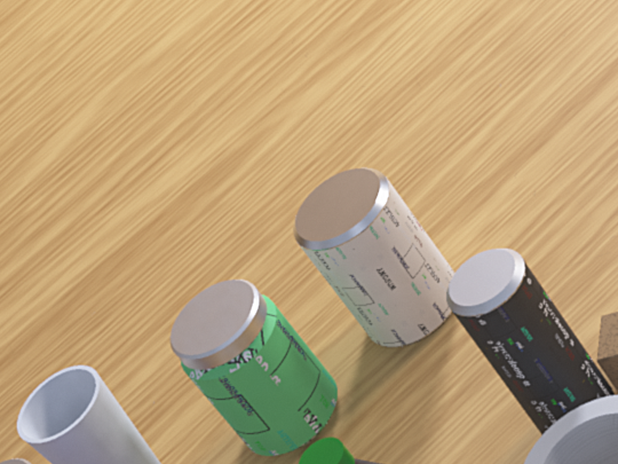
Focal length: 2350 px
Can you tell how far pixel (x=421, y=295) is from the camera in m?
1.59
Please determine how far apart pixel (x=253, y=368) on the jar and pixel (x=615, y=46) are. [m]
0.39
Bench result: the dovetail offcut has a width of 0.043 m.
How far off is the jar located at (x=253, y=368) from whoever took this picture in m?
1.55
